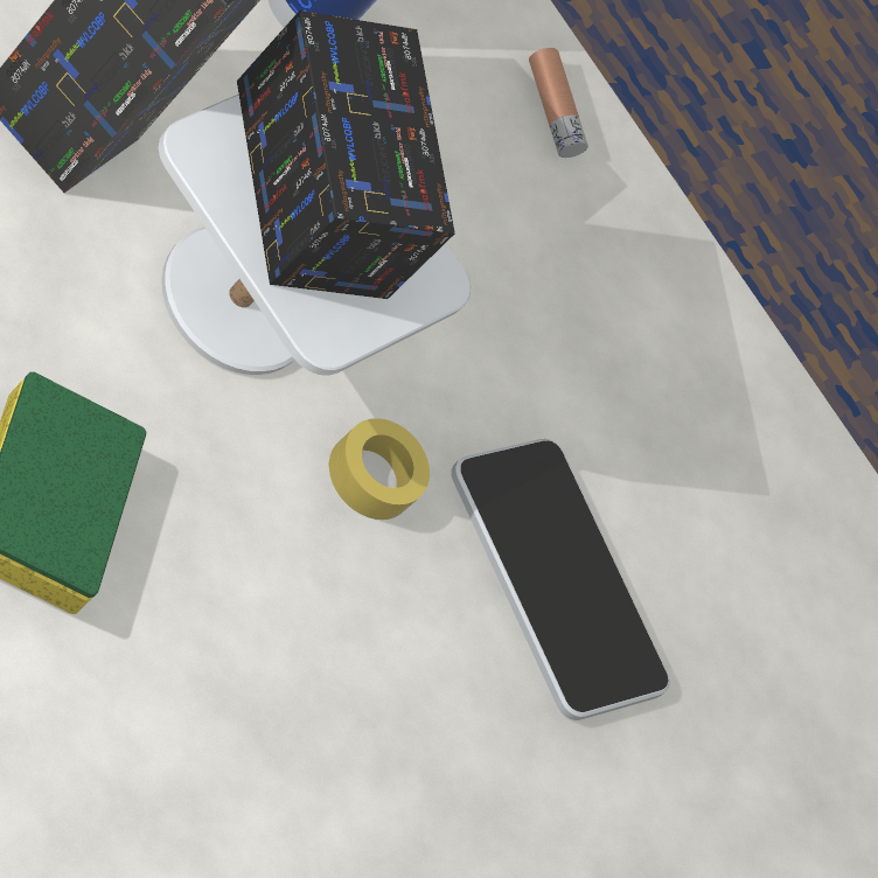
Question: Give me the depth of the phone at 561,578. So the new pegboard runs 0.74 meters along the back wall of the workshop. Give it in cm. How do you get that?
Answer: Real size ≈ 15.9 cm
Edge pixels: (501, 448), (621, 708)
Size in pixels = √((621 − 501)² + (708 − 448)²) = 286 px
Focal length ≈ 4090 px
Distance from the camera = focal length × real size ÷ size in pixels = 4090 × 15.9 ÷ 286 = 227.4 cm
